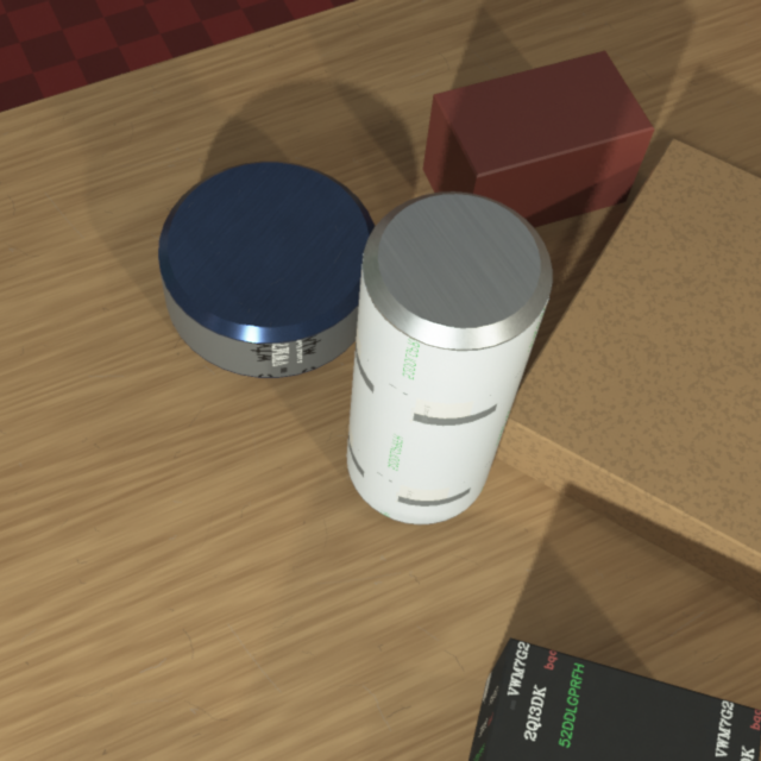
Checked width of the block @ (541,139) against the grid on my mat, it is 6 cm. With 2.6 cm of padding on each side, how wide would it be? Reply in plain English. That comes to 11.2 cm.
